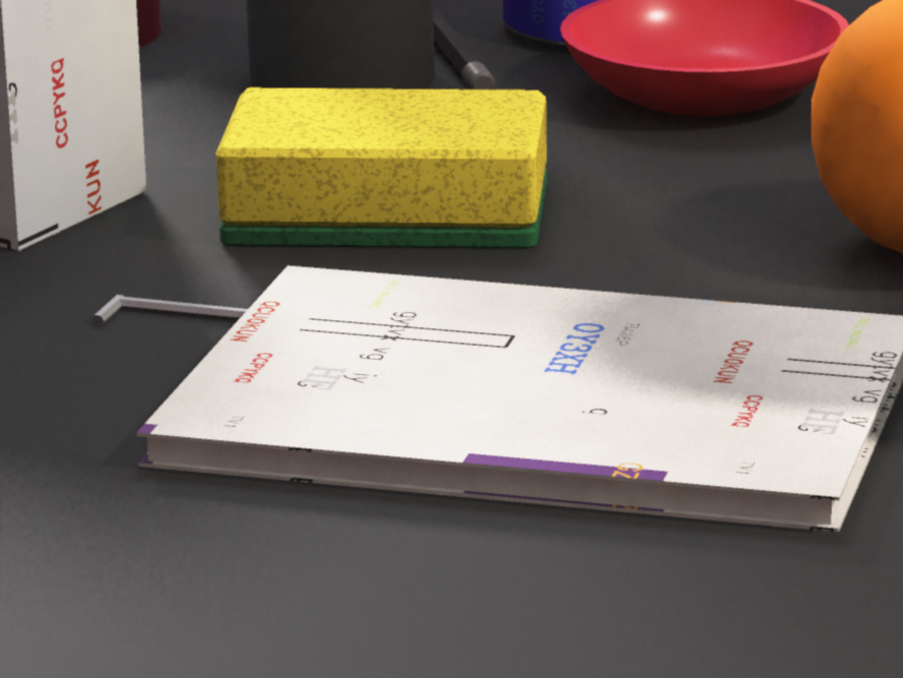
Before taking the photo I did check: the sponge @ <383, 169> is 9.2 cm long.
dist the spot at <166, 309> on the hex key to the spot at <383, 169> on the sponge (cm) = 7.8
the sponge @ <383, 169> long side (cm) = 9.2
